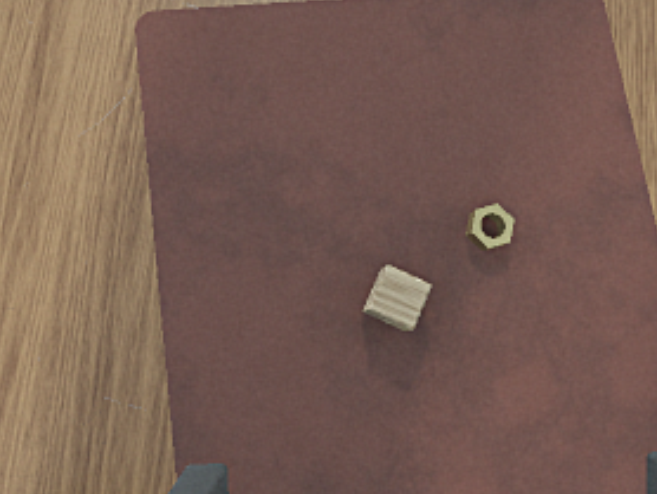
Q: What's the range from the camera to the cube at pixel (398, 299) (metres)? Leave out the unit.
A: 0.335
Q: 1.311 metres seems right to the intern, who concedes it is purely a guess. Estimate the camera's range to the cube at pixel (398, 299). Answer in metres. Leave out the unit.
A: 0.335
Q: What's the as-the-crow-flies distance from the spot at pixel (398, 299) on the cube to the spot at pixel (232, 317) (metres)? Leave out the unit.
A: 0.101
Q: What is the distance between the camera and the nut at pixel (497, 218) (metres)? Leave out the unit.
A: 0.368
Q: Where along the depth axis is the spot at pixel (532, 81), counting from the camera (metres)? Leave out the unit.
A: 0.392
